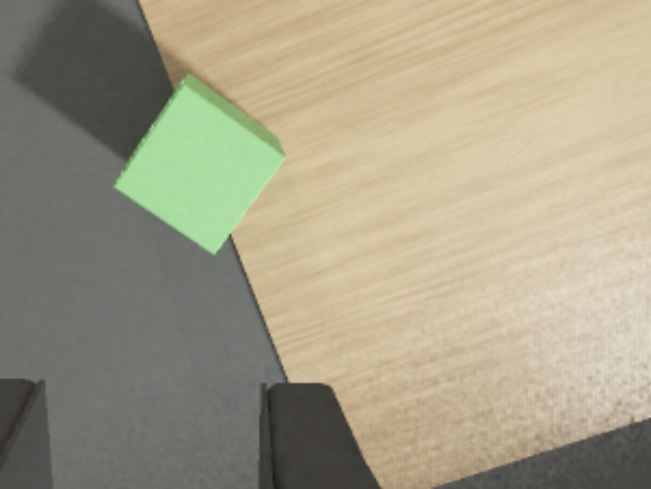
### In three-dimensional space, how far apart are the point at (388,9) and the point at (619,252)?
I'd say 127 mm.

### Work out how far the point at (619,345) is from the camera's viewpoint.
About 341 mm from the camera.

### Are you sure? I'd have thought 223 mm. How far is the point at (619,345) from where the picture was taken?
341 mm, roughly.

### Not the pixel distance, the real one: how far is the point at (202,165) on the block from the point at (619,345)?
Around 184 mm, point to point.

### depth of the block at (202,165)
Looks like 262 mm.

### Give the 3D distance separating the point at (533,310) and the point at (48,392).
About 194 mm apart.

